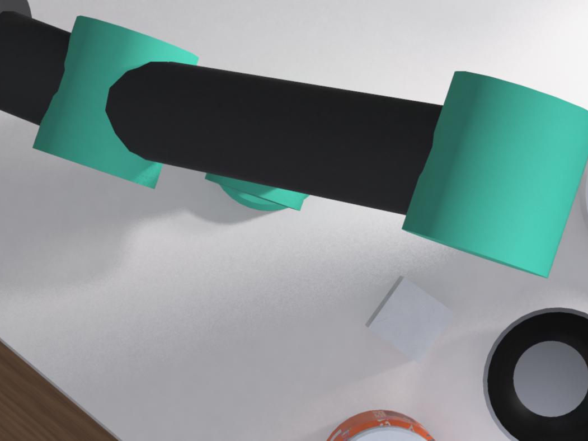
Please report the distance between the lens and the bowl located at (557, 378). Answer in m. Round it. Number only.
1.4

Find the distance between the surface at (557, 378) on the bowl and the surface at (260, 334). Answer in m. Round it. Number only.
0.2

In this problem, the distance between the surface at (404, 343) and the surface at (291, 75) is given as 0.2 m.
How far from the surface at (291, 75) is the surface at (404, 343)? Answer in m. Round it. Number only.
0.2

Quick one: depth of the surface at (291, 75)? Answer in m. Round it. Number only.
1.4

